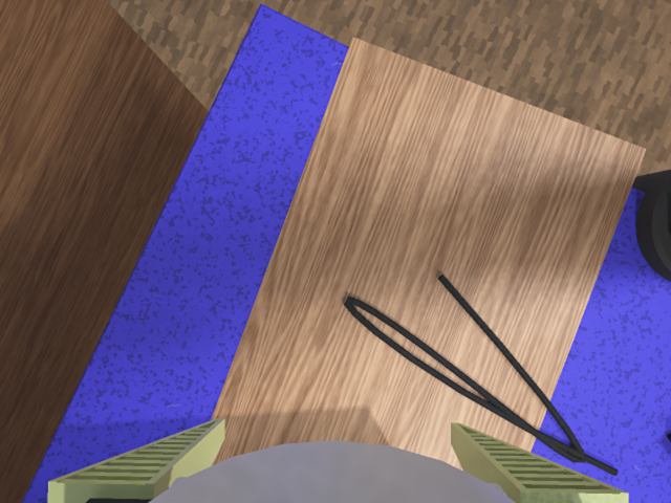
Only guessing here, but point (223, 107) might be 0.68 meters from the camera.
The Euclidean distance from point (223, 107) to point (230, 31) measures 0.919 meters.
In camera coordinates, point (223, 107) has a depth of 0.347 meters.
